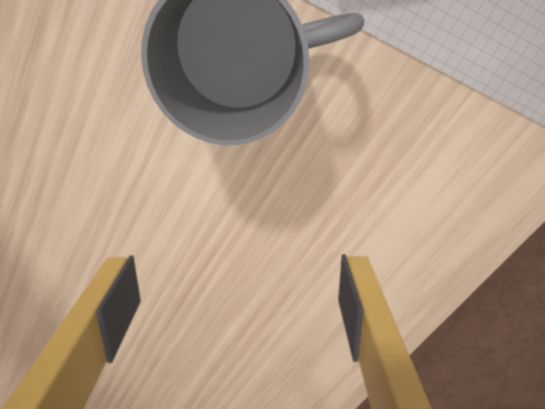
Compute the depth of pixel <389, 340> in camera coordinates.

88 mm

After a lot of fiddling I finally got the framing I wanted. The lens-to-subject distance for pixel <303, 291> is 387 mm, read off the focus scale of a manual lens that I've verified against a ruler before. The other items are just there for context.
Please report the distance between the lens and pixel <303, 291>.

387 mm

